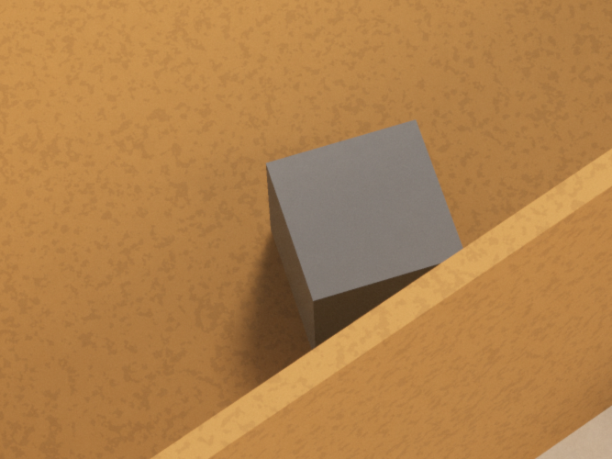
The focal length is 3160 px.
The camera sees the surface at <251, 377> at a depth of 66.5 centimetres.
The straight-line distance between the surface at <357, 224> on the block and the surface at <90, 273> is 6.6 centimetres.
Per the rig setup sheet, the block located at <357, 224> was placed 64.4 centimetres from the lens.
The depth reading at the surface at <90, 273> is 67.6 centimetres.
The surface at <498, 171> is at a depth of 68.4 centimetres.
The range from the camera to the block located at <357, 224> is 64.4 centimetres.
